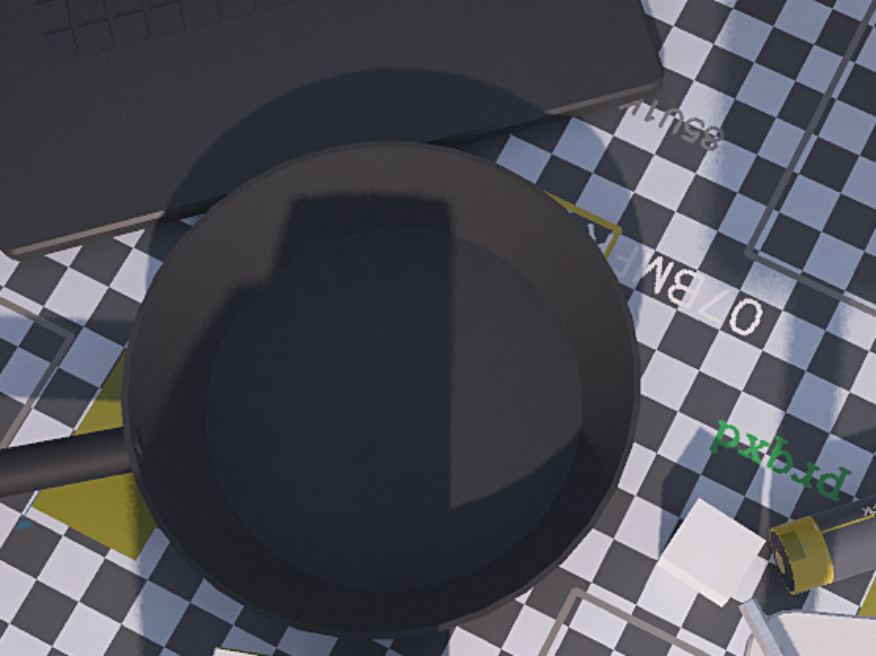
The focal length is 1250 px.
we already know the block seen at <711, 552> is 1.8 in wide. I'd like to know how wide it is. 1.8 in
